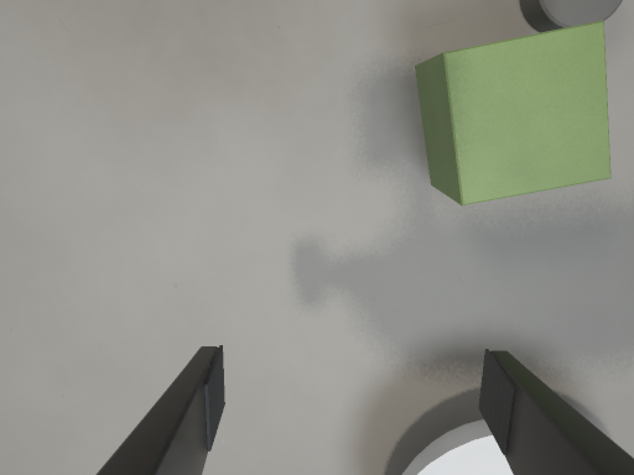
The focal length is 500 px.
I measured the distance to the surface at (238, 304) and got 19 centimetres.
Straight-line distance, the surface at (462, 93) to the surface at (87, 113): 13 centimetres.
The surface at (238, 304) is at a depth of 19 centimetres.
